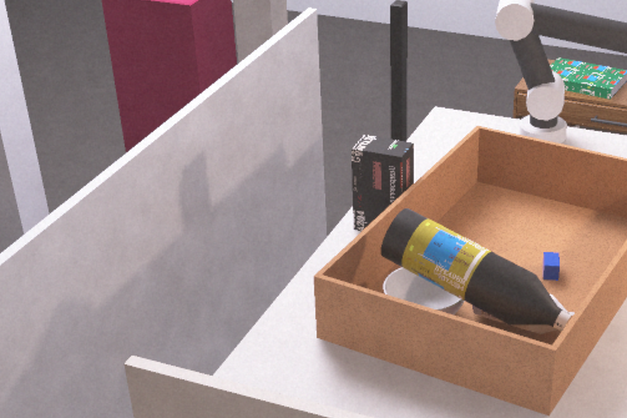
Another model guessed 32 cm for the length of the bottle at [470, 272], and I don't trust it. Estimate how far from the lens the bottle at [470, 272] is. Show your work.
Physical size ≈ 31.2 cm
Edge pixels: (387, 229), (567, 322)
Size in the image = √((567 - 387)² + (322 - 229)²) = 203 px
Focal length ≈ 1090 px
Distance from the camera = focal length × physical size / size in the image = 1090 × 31.2 / 203 = 167.5 cm
